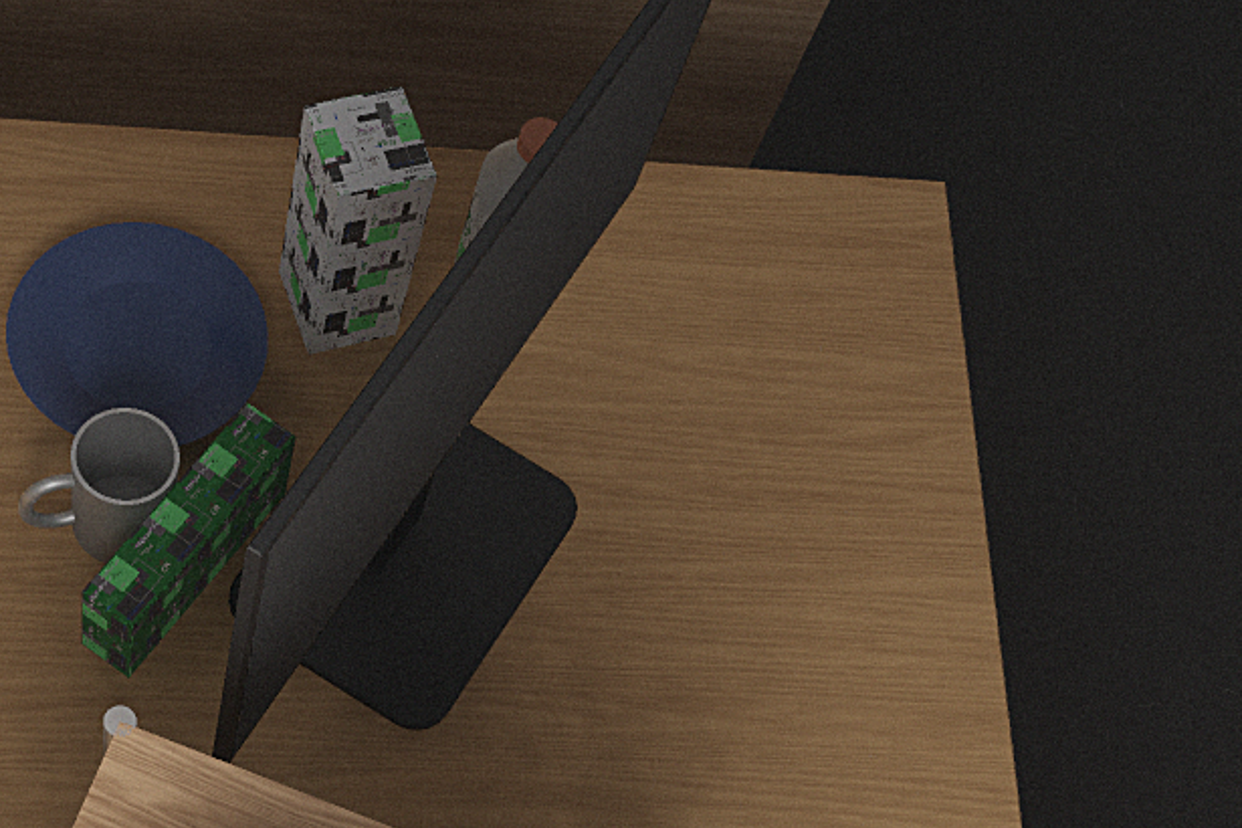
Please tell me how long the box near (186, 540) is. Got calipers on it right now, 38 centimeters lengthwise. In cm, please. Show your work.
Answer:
Physical size = 38.0 cm (from the question)
There's nothing to calculate: the length is 38.0 cm.
